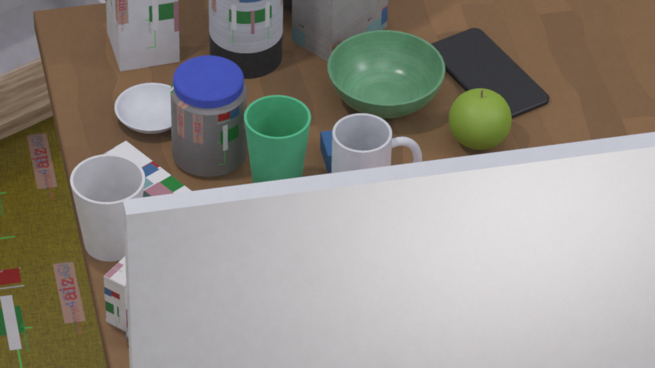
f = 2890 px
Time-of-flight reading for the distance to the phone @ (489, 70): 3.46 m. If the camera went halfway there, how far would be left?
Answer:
1.73 m
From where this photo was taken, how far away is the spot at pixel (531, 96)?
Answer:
3.43 m
